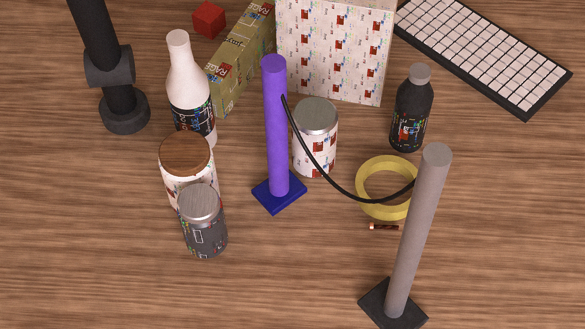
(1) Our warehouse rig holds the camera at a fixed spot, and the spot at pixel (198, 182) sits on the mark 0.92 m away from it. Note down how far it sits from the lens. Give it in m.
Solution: 0.92 m
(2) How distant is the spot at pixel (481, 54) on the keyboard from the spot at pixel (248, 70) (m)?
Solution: approx. 0.355 m
